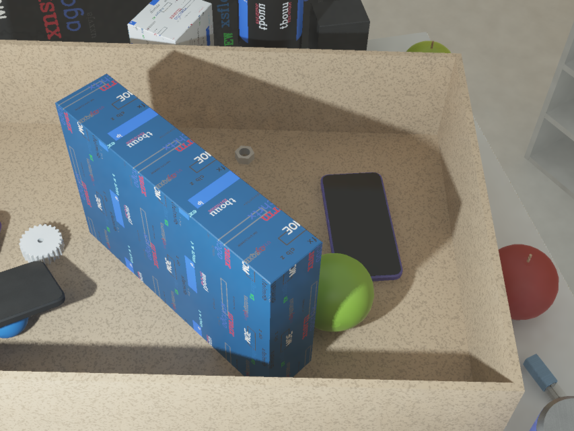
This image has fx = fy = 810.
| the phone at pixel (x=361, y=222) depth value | 860 mm |
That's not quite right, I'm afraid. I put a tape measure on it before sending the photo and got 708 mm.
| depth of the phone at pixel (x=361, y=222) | 708 mm |
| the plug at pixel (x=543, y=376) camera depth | 615 mm |
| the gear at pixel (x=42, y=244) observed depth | 677 mm |
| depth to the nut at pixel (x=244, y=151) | 762 mm |
